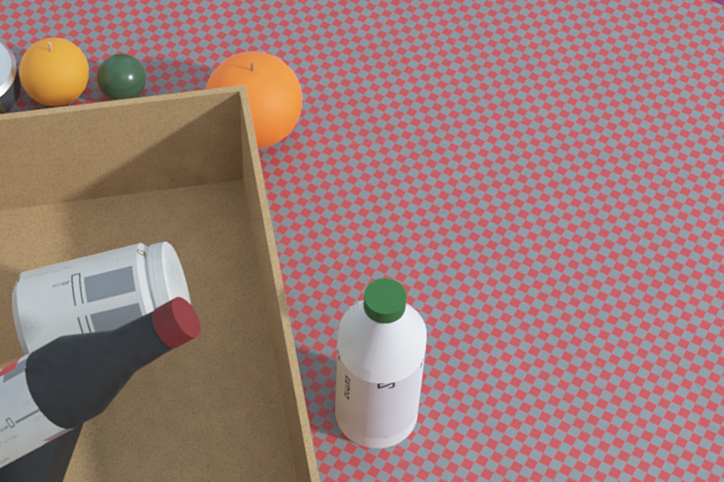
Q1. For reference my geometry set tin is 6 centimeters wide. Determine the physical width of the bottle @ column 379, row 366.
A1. ~6 centimeters.

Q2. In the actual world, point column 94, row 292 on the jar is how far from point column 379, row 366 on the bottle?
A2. ~21 centimeters.

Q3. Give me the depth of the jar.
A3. ~123 centimeters.

